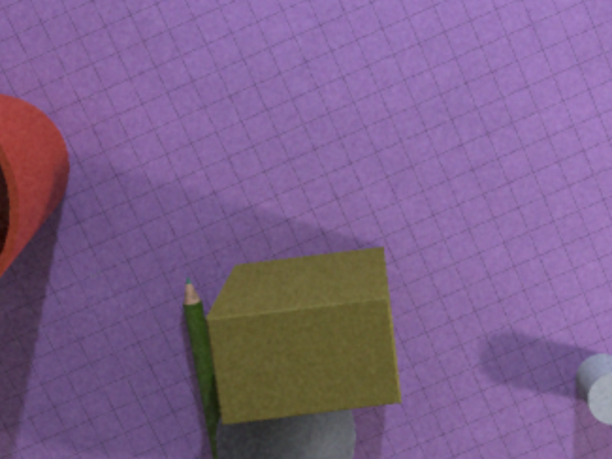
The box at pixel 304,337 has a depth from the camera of 0.337 meters.
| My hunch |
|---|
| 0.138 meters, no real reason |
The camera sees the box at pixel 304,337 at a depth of 0.337 meters.
